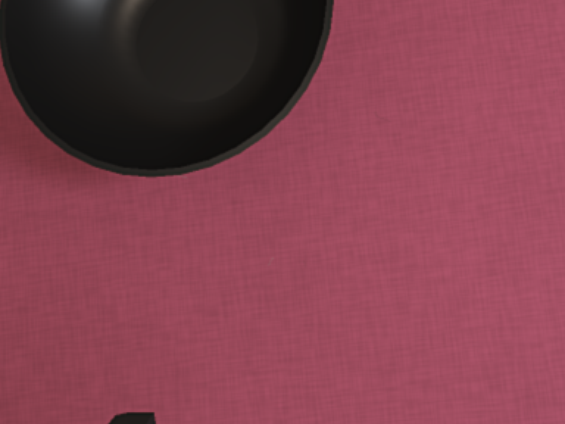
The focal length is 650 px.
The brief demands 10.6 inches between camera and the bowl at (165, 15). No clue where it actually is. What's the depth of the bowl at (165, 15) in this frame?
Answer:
approximately 12.8 inches
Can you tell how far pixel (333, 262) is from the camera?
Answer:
approximately 11.5 inches
